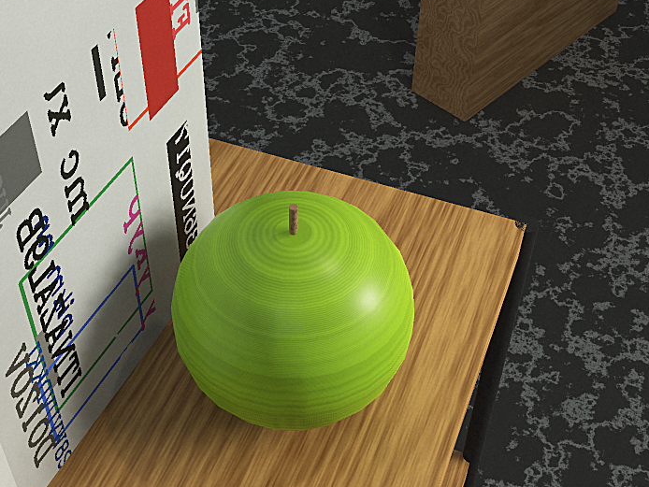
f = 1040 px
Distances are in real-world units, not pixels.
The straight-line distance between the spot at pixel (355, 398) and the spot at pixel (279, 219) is 2.2 in.
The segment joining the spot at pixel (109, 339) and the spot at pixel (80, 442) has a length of 1.4 in.
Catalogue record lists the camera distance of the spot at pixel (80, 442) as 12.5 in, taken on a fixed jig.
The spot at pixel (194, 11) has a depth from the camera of 11.6 in.
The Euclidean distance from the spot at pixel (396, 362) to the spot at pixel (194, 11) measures 4.6 in.
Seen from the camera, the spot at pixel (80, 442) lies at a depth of 12.5 in.
